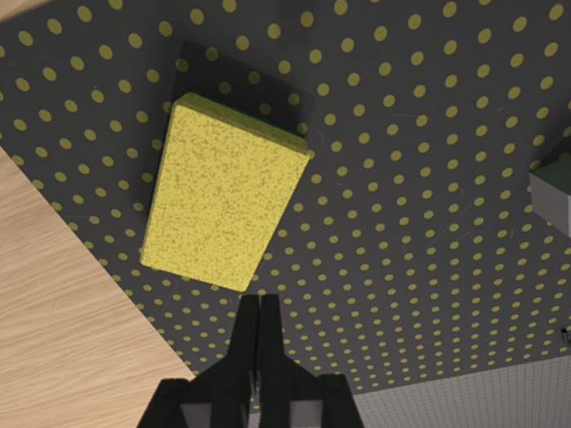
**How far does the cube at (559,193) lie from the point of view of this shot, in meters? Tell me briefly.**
That's 0.18 metres.

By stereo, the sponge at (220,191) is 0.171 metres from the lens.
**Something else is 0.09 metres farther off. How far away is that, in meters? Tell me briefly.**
That comes to 0.261 metres.

